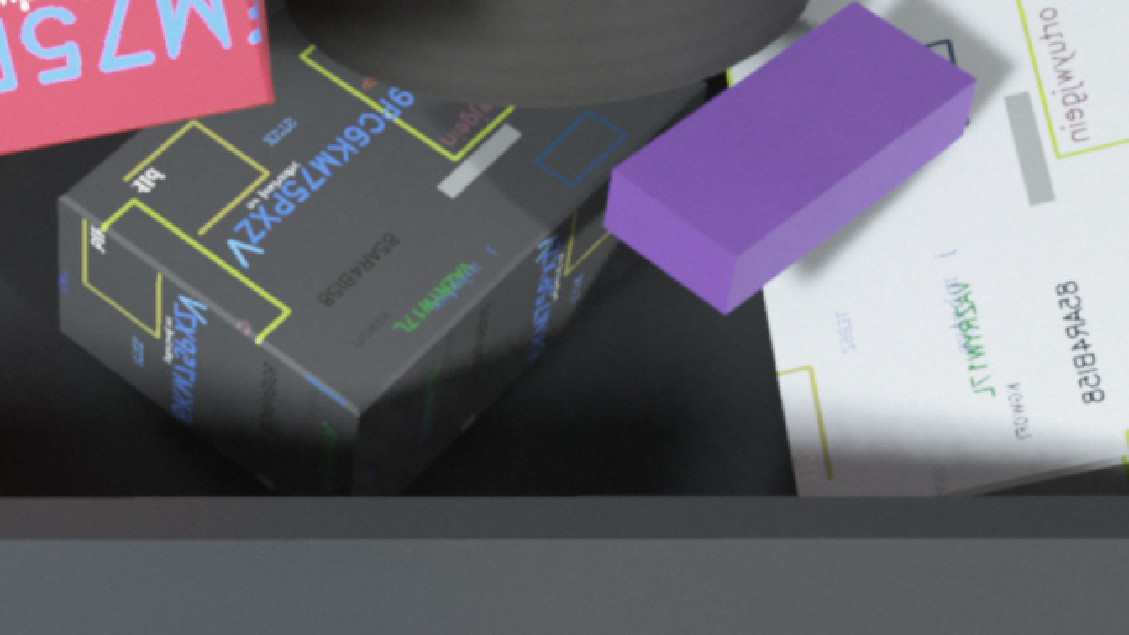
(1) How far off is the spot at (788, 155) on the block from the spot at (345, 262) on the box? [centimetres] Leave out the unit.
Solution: 7.1
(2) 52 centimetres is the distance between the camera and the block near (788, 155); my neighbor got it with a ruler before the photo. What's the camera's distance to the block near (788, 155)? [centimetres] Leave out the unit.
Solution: 52
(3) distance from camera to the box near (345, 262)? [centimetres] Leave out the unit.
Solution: 53.7
